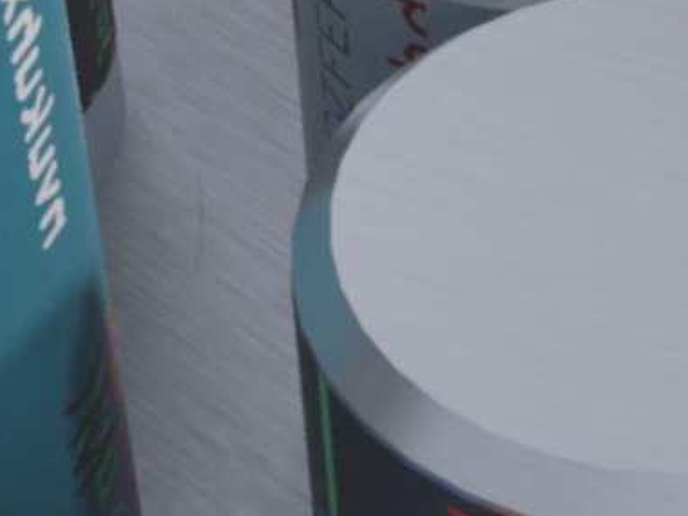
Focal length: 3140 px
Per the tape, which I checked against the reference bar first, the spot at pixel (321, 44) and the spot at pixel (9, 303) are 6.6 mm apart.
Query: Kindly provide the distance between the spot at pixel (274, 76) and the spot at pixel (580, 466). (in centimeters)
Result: 21.3 cm.
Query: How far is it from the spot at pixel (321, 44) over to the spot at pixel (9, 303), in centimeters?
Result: I think there's been a mix-up: it looks like 6.6 cm, not 6.6 mm.
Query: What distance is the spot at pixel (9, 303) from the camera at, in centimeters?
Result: 31.7 cm.
